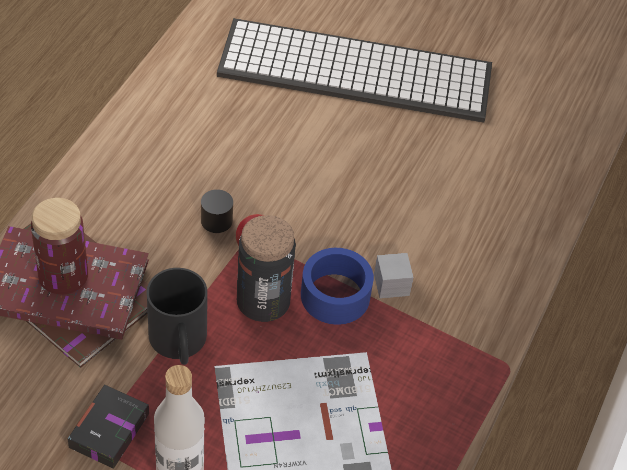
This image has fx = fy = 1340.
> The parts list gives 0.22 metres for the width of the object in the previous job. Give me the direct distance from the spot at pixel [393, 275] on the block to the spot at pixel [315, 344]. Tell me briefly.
Close to 0.15 metres.
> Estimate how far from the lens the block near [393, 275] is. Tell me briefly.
1.88 metres.
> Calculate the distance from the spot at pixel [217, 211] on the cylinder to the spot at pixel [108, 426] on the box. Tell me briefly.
They're about 0.37 metres apart.
